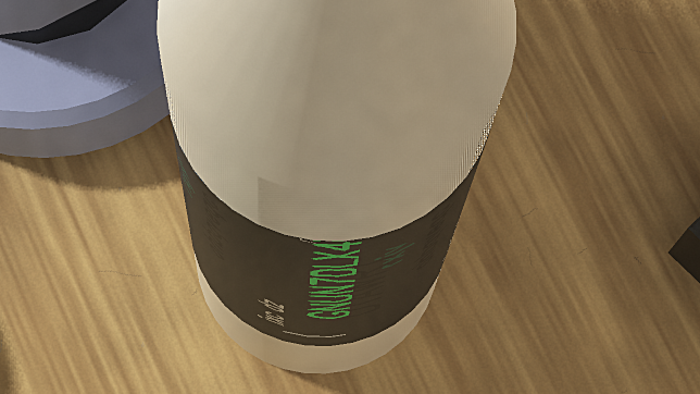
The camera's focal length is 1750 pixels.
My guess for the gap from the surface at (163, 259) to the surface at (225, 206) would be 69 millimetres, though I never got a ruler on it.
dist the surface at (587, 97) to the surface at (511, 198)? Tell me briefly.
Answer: Close to 43 millimetres.
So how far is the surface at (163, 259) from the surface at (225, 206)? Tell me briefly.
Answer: Roughly 153 millimetres in a straight line.
